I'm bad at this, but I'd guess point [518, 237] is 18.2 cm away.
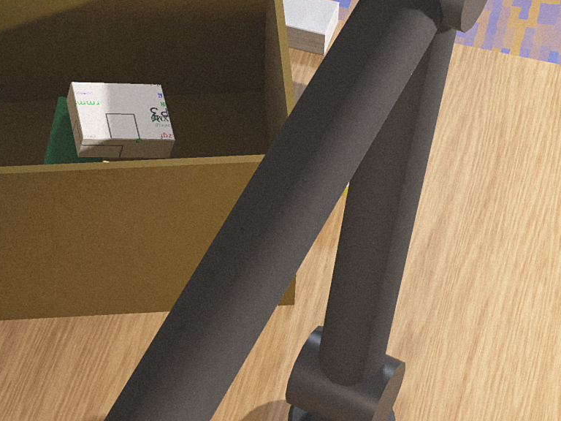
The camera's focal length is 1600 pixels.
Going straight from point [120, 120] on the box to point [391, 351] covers 34.6 cm.
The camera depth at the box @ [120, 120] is 154.6 cm.
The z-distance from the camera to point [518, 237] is 166.1 cm.
